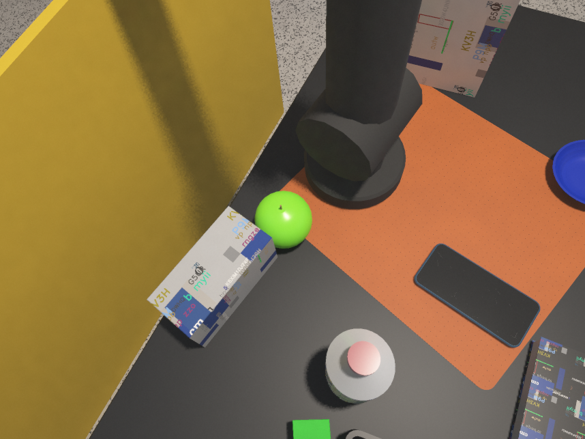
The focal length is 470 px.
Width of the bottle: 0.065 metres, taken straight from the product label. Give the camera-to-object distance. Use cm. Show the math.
Actual size ≈ 6.5 cm (given)
Edges: (326, 365), (395, 365)
Apparent size = 395 - 326 = 69 px
Distance from the camera = focal length · actual size / apparent size = 470 · 6.5 / 69 = 44.3 cm
